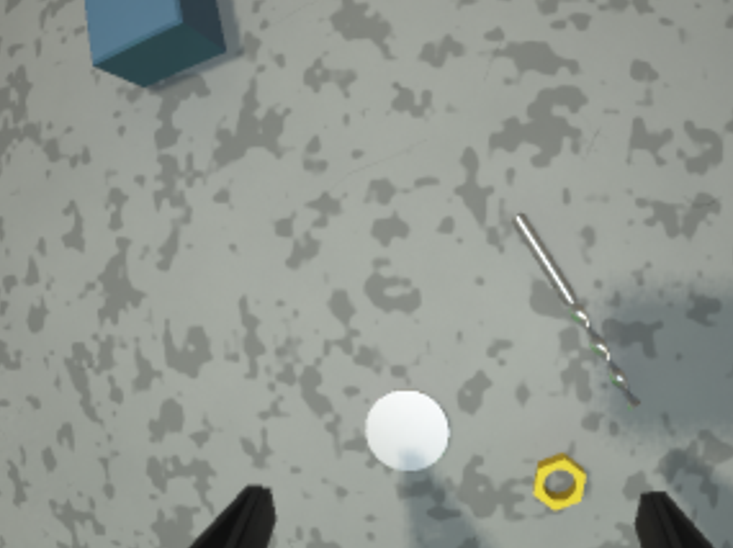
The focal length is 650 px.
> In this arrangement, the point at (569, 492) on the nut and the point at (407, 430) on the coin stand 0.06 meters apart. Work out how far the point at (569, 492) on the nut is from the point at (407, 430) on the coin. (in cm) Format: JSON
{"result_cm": 6}
